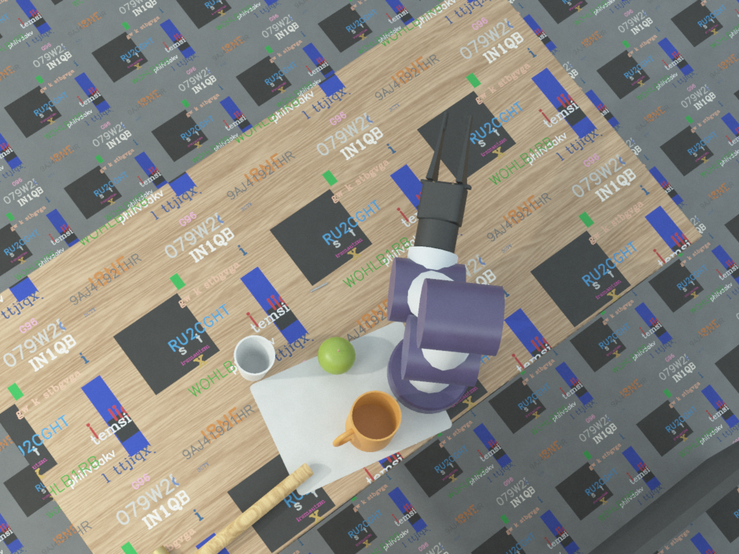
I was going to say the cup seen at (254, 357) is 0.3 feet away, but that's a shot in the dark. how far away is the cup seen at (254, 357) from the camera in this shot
About 9 feet from the camera.
